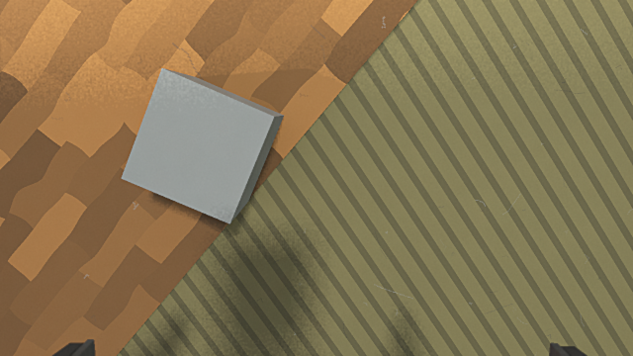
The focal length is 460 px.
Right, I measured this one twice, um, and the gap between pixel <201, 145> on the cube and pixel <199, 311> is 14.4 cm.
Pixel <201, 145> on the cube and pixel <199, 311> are 14.4 cm apart.
